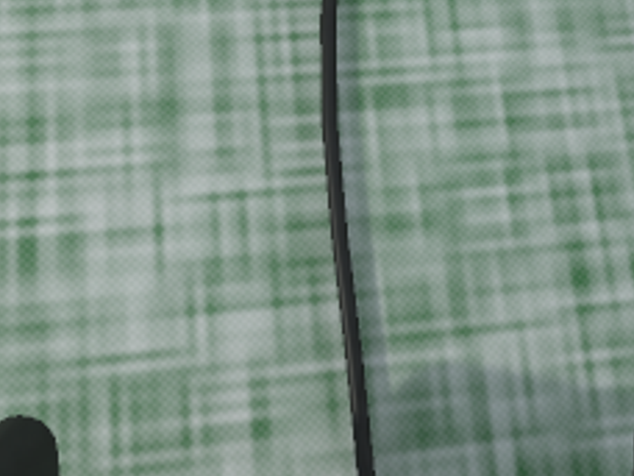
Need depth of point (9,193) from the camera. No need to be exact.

18 cm

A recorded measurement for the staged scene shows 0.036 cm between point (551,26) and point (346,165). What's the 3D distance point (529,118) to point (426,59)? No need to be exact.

3 cm

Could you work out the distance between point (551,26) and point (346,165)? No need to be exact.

I think there's been a mix-up: it looks like 6 cm, not 0.036 cm.

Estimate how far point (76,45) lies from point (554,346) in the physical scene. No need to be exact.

12 cm

